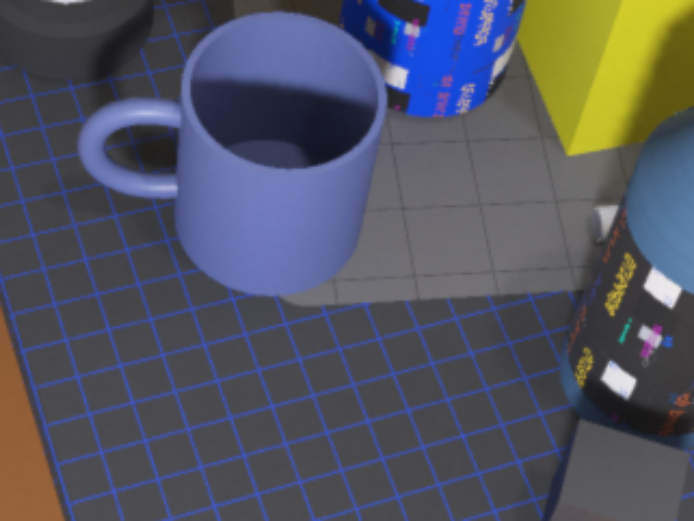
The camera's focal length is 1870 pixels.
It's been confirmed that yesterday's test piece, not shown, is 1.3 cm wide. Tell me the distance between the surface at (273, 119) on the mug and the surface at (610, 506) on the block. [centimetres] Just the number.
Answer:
21.5
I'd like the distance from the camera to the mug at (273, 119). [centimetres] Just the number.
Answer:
75.1
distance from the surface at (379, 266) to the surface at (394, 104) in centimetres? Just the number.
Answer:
7.4
